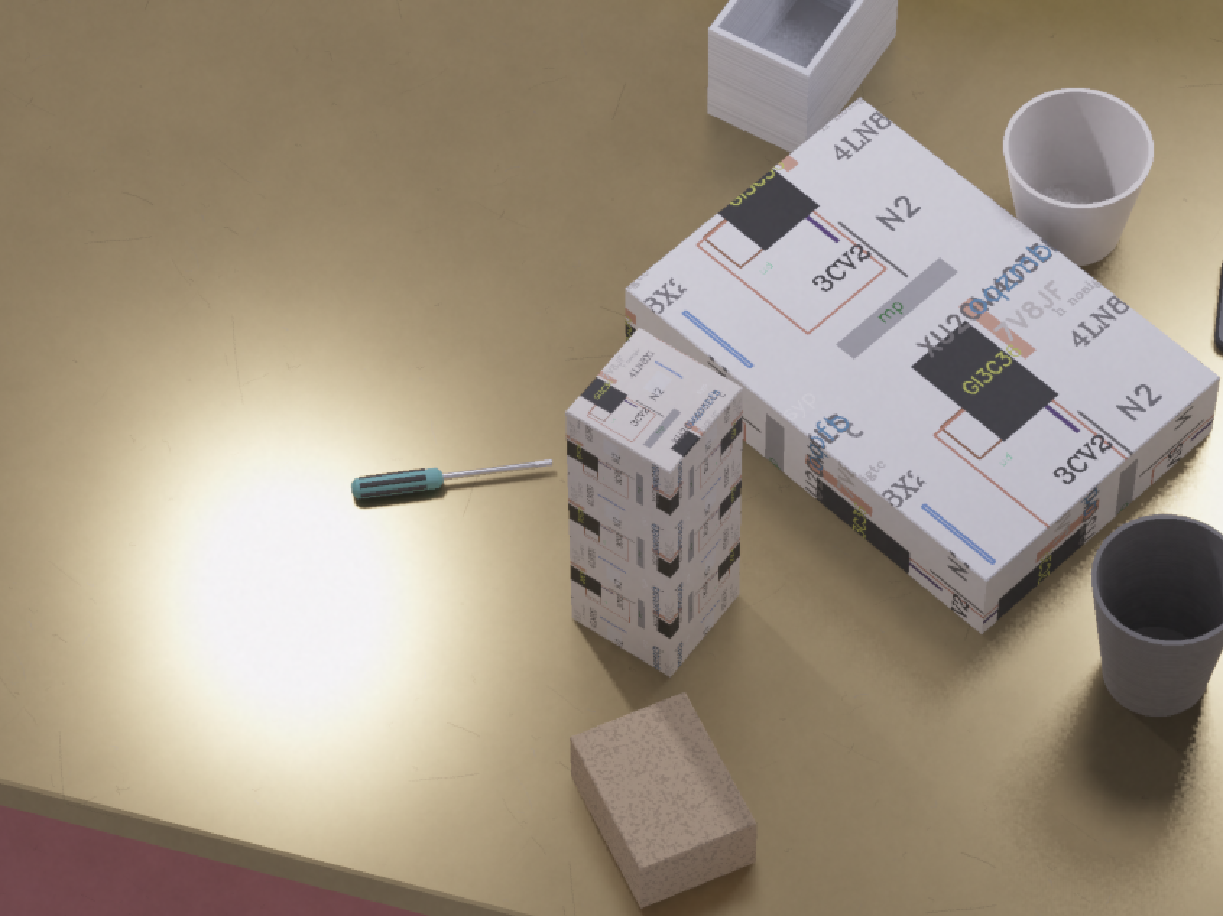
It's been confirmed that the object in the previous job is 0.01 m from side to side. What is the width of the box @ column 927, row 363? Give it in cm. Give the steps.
Distance from the camera ≈ 311.6 cm
Edge pixels: (810, 492), (1027, 227)
Size in pixels = √((1027 - 810)² + (492 - 227)²) = 343 px
Focal length ≈ 5310 px
True size = distance from the camera · size in pixels / focal length = 311.6 · 343 / 5310 = 20.1 cm
